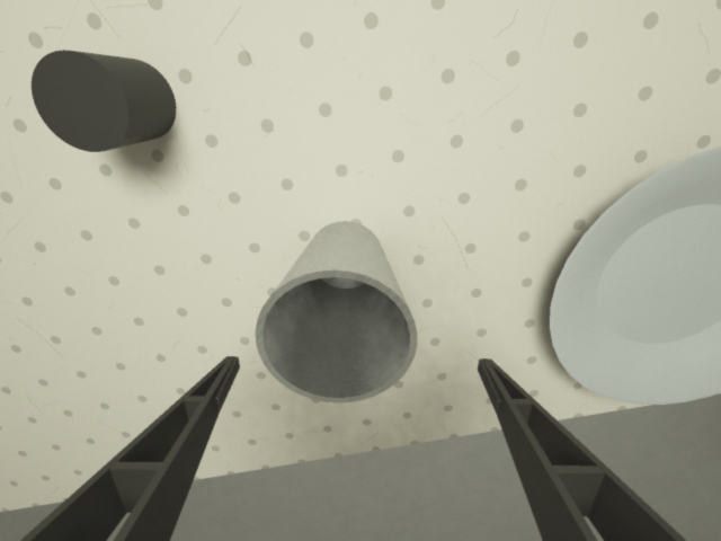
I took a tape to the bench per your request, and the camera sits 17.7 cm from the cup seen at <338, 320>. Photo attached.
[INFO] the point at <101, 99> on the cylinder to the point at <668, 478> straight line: 196.3 cm
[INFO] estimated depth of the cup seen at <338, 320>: 17.7 cm
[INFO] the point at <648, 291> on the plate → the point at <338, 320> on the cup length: 16.5 cm
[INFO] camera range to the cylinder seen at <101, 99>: 12.9 cm
